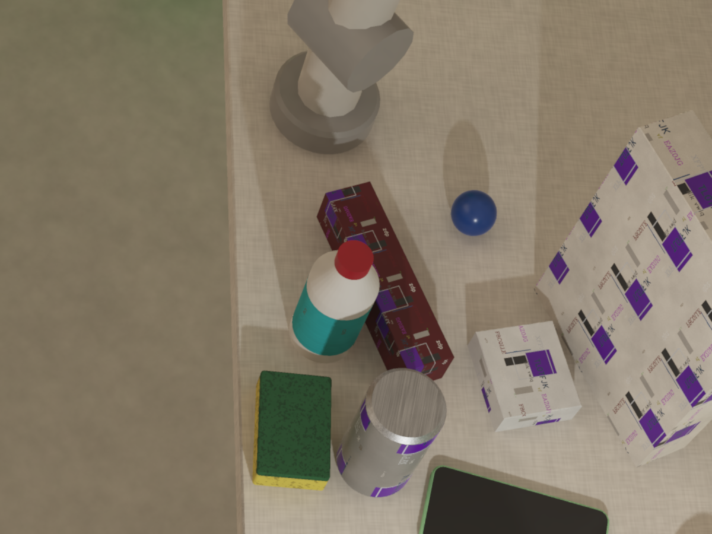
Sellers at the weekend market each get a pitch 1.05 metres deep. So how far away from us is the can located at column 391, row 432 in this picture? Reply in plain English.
Along the camera's viewing axis, the can located at column 391, row 432 is 1.29 metres out.

